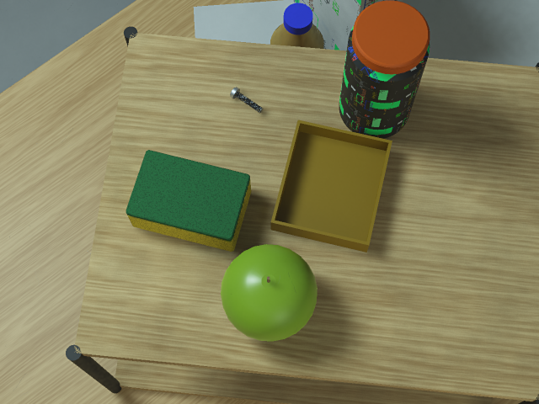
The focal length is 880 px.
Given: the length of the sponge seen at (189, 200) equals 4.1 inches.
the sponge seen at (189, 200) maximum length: 4.1 inches
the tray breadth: 3.7 inches
